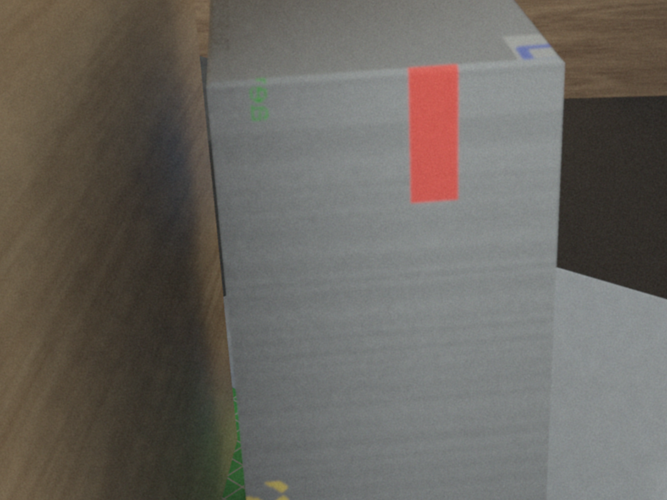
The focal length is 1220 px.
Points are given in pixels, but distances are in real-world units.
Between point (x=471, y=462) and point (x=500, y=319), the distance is 1.3 in.
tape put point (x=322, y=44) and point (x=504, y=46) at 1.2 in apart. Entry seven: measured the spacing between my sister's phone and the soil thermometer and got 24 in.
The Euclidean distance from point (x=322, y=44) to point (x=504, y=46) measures 1.2 in.
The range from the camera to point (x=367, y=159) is 7.8 in.
